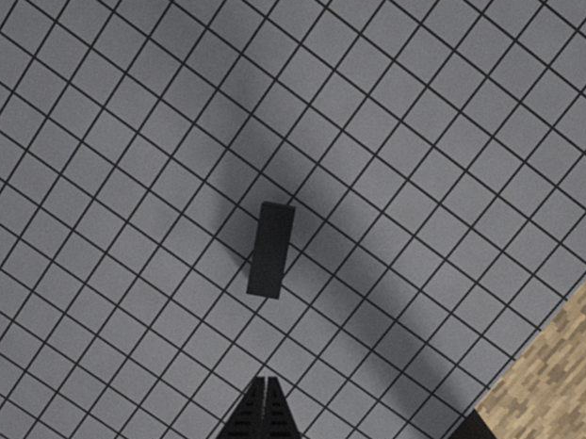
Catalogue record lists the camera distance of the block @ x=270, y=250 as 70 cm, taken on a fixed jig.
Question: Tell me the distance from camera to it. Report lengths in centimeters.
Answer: 70

